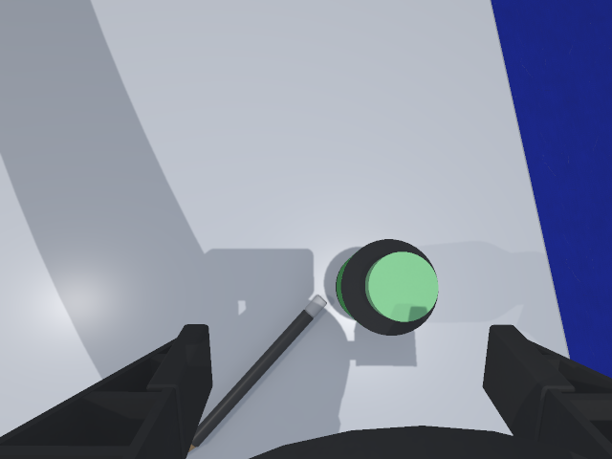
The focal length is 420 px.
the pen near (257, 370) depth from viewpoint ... 269 millimetres
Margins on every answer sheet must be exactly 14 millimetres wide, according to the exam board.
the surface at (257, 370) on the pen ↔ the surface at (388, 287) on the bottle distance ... 130 millimetres
